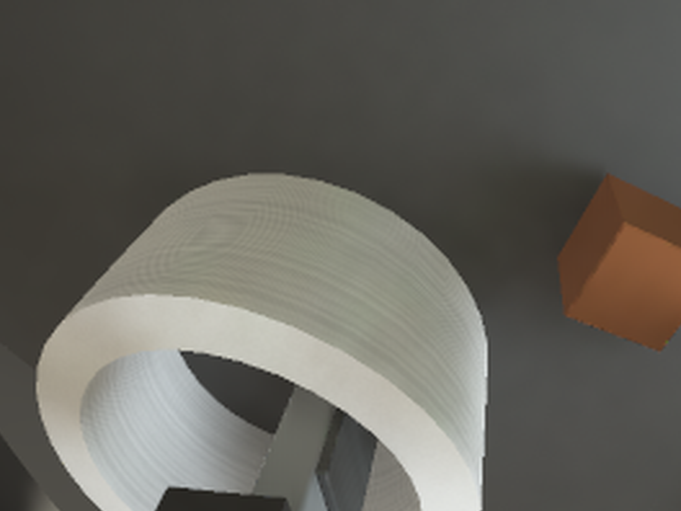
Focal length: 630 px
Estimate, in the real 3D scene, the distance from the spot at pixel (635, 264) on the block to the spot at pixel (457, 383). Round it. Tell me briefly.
4 centimeters or so.
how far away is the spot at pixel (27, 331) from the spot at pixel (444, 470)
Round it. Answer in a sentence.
It's about 15 centimeters.
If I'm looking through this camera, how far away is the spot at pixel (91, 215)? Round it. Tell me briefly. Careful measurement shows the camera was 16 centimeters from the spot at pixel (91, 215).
16 centimeters.
